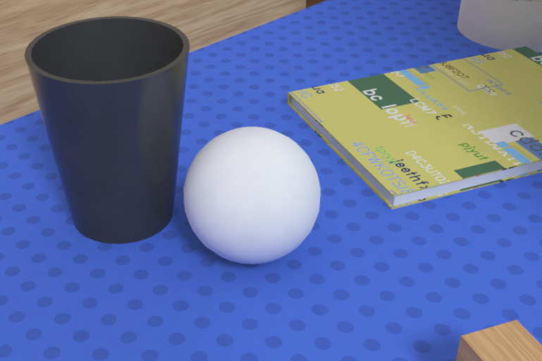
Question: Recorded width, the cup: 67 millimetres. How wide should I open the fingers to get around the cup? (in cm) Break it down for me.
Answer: True span = 6.7 cm (as stated)
No estimate is needed, so the answer is 6.7 cm.
